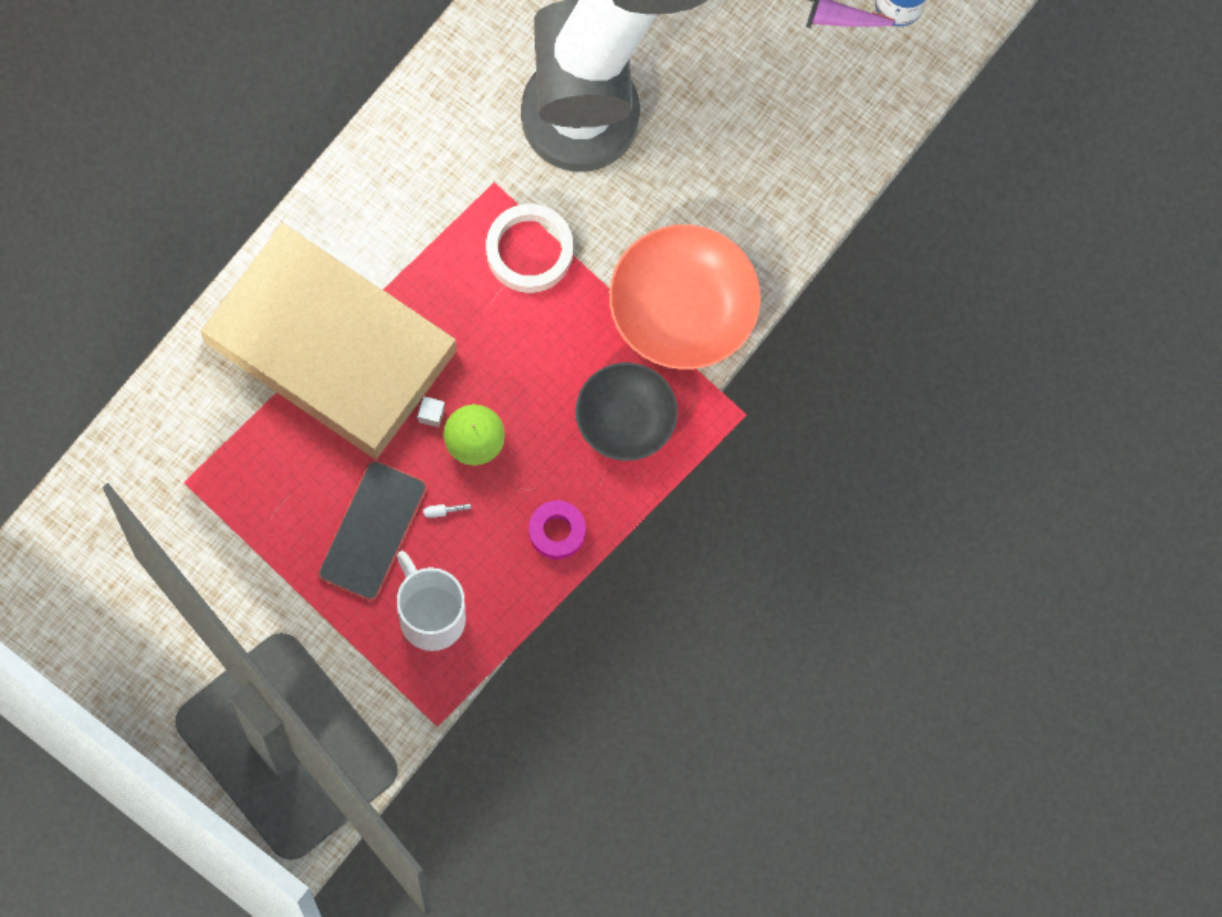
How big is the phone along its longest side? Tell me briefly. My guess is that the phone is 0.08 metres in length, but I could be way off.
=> Maybe 0.15 metres.
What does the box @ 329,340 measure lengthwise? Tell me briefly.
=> It's 0.25 metres long.
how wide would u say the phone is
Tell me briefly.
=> Probably around 0.07 metres.
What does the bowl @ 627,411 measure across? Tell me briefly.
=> Something like 0.12 metres.
